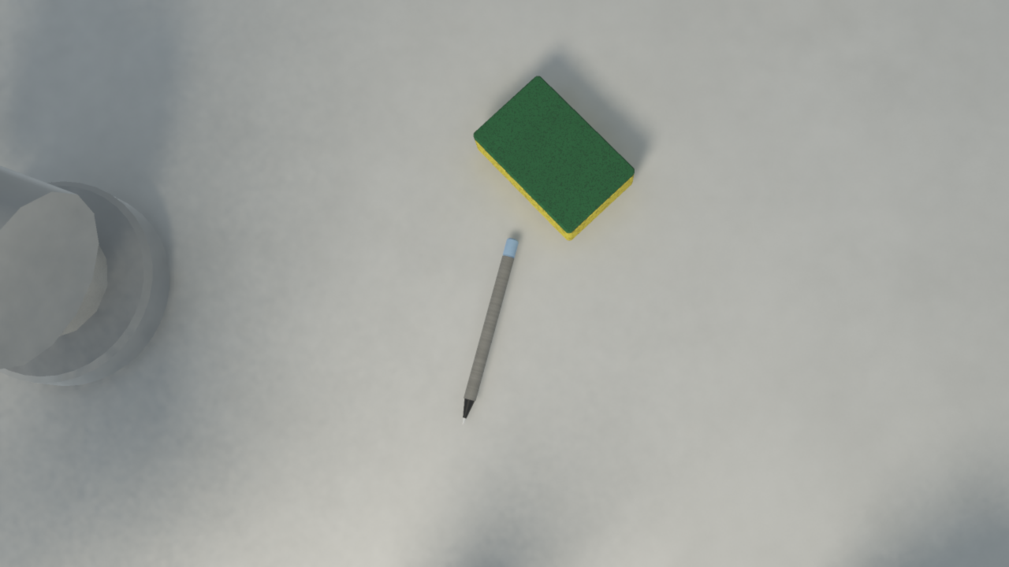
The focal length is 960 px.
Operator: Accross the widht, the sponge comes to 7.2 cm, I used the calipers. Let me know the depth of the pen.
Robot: The camera is 71.5 cm from the pen.
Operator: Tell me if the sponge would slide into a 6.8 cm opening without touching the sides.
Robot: No.
